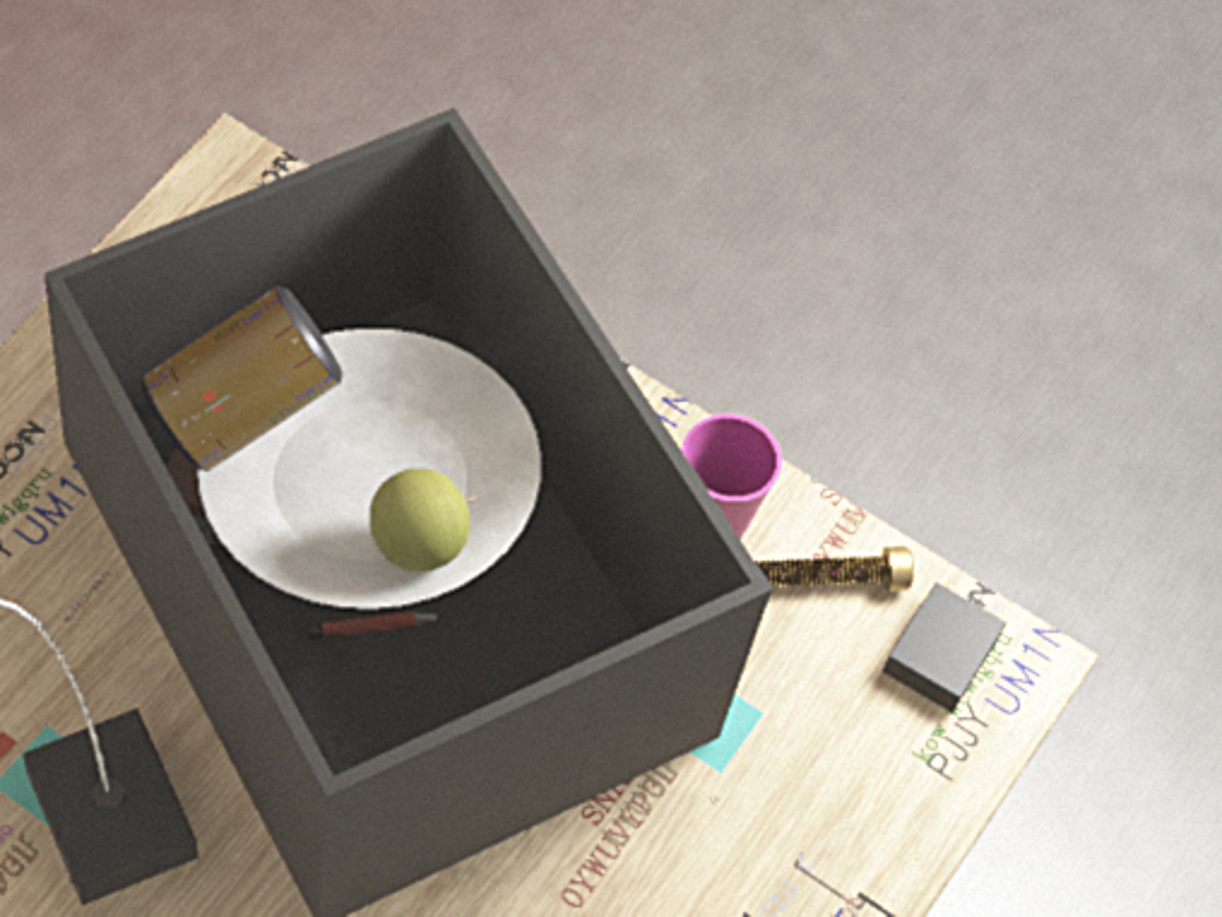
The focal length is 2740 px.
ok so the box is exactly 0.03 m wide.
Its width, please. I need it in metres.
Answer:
0.03 m
